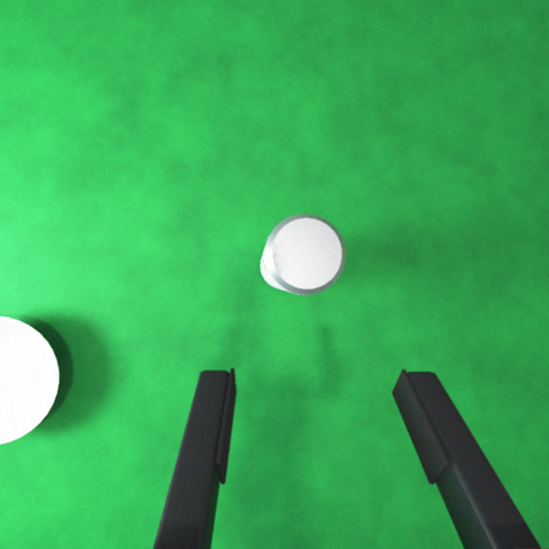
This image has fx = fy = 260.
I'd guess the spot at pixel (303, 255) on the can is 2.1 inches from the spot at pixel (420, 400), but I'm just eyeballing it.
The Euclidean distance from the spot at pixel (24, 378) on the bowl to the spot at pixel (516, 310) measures 22 inches.
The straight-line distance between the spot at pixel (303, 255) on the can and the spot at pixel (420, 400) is 3.8 inches.
